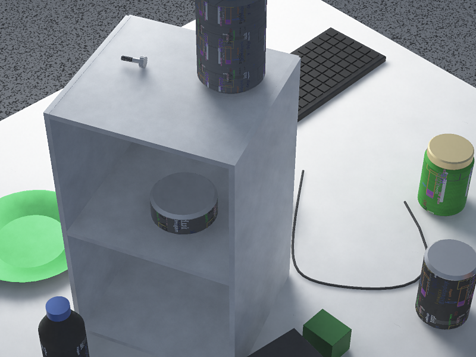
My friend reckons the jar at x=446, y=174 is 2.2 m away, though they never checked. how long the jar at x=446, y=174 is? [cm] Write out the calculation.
Depth ≈ 160.1 cm
Edge pixels: (439, 215), (453, 134)
Span in the image = √((453 - 439)² + (215 - 134)²) = 82 px
Focal length ≈ 1070 px
Physical span = depth · span in the image / focal length = 160.1 · 82 / 1070 = 12.3 cm
